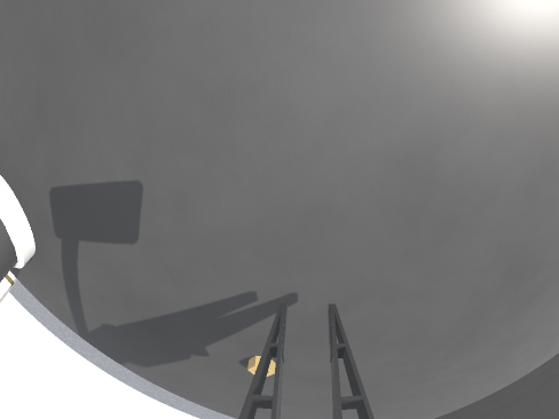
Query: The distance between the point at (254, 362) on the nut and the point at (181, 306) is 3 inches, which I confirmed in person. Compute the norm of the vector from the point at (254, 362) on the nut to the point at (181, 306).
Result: 3 inches
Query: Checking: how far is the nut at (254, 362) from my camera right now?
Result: 7.3 inches
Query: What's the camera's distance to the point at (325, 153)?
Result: 4 inches
